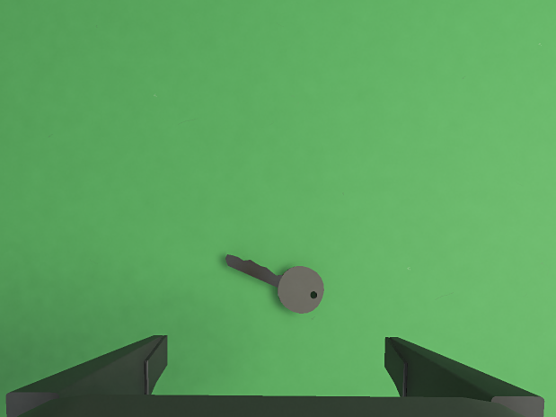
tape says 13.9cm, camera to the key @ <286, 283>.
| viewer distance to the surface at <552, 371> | 14.4cm |
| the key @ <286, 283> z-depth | 13.9cm |
